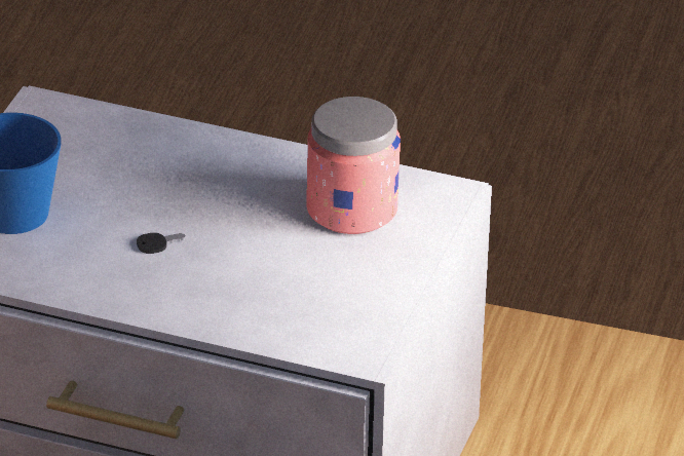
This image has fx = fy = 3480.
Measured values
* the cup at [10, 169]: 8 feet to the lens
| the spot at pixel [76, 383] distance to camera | 8 feet |
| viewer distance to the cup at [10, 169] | 8 feet |
